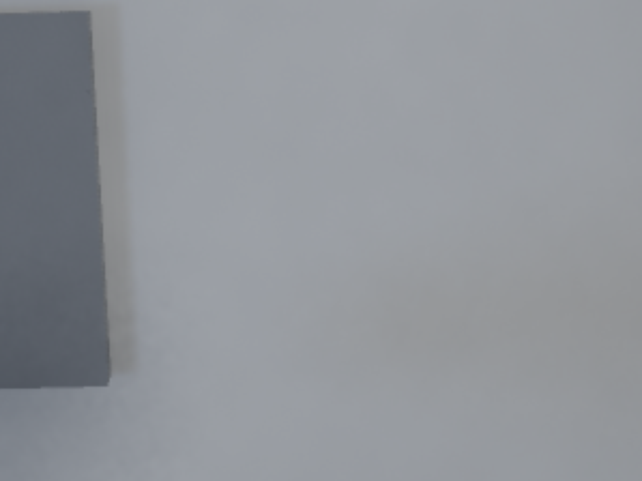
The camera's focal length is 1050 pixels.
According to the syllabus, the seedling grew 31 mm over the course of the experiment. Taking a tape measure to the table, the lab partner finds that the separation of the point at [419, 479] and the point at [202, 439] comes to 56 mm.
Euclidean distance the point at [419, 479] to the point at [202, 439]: 56 mm.
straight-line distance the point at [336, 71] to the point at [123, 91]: 49 mm.
